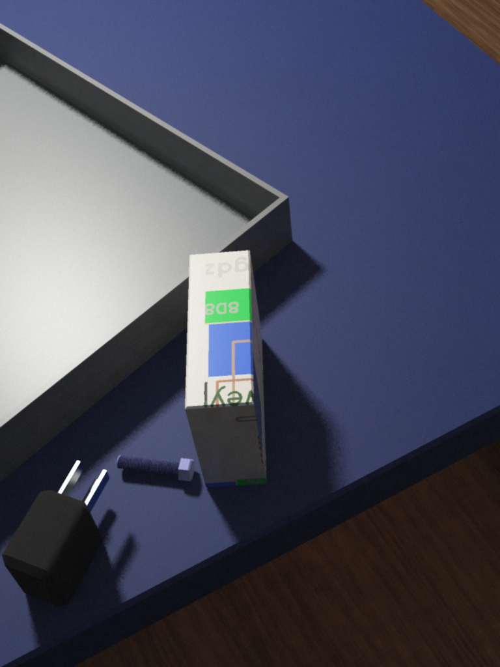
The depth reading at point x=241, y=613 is 106 centimetres.
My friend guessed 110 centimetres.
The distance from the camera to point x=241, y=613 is 106 centimetres.
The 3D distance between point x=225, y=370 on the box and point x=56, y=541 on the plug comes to 9 centimetres.
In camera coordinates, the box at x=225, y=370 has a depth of 37 centimetres.
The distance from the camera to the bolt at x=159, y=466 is 41 centimetres.
